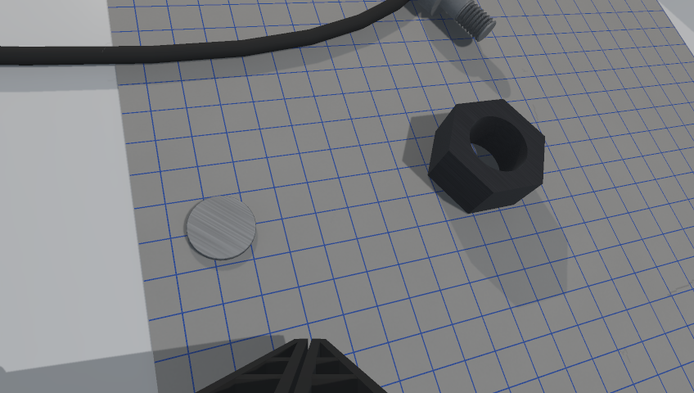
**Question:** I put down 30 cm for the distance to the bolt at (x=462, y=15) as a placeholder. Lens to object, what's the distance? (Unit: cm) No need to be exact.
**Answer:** Approx. 22 cm

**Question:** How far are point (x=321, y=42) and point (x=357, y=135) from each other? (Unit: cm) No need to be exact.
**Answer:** Approx. 5 cm

